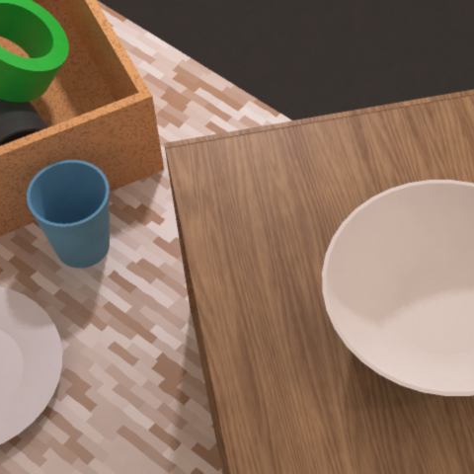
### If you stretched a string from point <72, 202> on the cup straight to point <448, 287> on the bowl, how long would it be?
Around 47.5 cm.

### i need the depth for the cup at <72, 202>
Around 119.9 cm.

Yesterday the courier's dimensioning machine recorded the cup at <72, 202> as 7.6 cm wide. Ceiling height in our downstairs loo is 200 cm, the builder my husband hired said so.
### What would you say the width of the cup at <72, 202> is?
7.6 cm.

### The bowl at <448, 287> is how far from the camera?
Around 86.6 cm.

